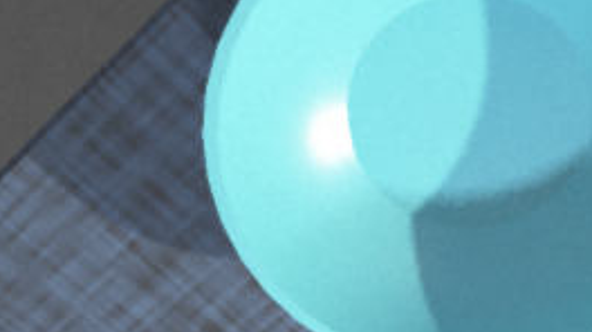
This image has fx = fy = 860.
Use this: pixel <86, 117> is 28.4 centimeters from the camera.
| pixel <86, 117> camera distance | 28.4 centimeters |
